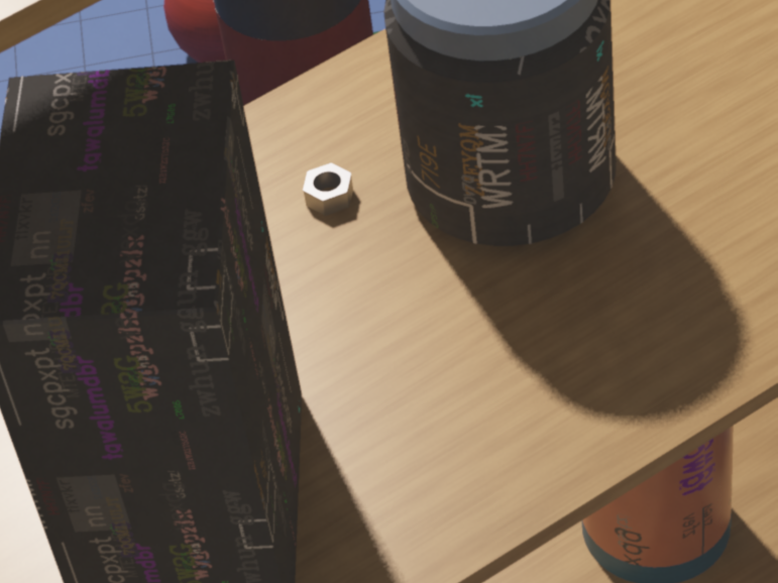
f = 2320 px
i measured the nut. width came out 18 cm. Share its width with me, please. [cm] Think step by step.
18 cm can't be right, so I'll go by the picture.
Depth ~ 83.6 cm
Edge pixels: (305, 197), (351, 181)
Size in pixels = sqrt((351 - 305)**2 + (197 - 181)**2) = 49 px
True size = depth * size in pixels / focal length = 83.6 * 49 / 2320 = 1.8 cm
